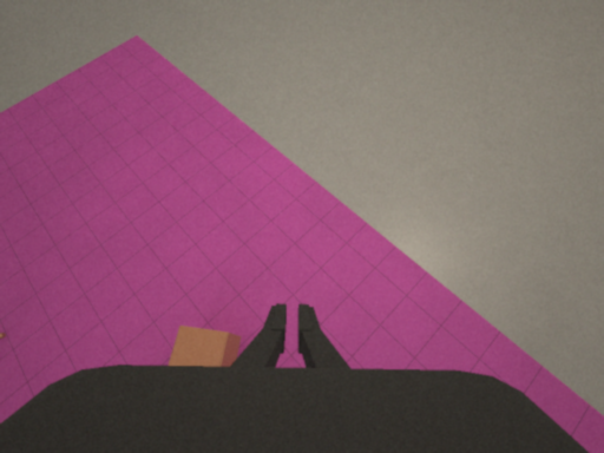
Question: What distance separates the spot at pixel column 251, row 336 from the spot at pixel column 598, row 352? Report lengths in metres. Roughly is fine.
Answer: About 1.16 m apart.

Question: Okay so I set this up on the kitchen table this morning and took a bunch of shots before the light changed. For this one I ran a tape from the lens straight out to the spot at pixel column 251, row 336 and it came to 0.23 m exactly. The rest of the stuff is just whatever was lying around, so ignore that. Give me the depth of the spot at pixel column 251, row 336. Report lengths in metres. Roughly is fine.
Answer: The depth is 0.23 m.

